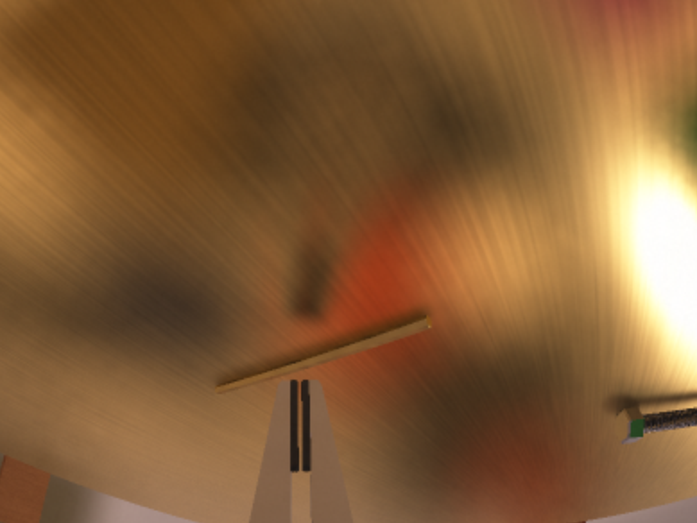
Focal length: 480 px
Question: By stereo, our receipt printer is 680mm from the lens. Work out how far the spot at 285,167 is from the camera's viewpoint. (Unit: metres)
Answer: Approximately 0.077 meters.

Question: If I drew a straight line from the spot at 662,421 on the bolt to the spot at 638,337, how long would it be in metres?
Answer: Approximately 0.073 meters.

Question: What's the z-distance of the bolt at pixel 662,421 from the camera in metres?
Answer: Approximately 0.16 meters.

